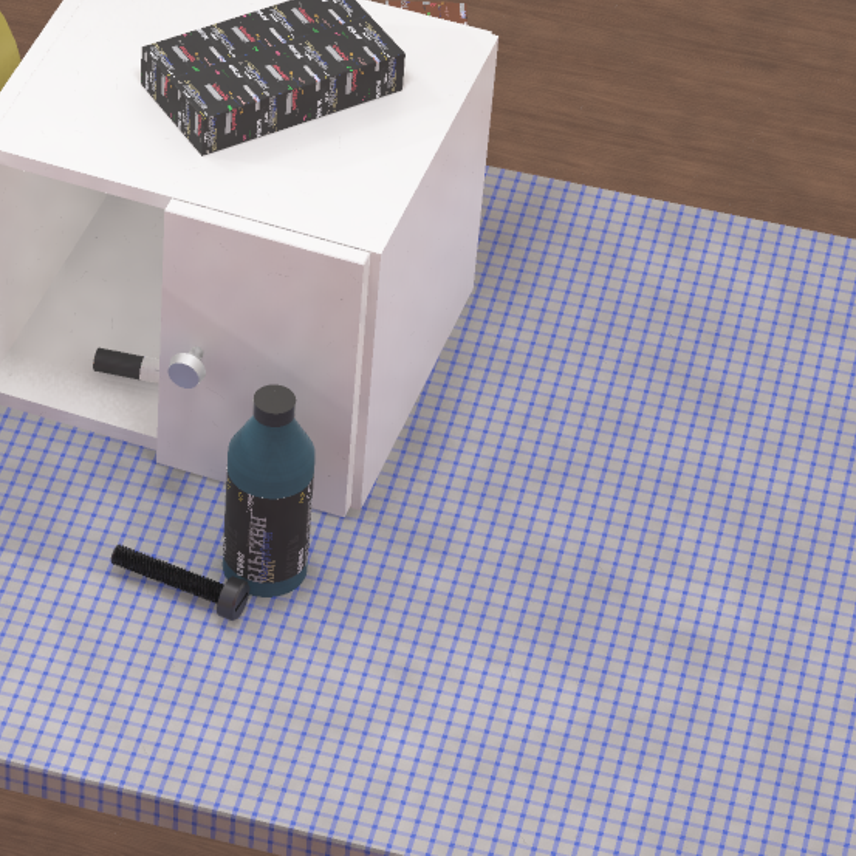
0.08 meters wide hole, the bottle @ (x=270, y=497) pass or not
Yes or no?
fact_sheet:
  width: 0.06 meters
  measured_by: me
yes
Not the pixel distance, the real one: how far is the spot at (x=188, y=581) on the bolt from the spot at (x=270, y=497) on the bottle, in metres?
0.1
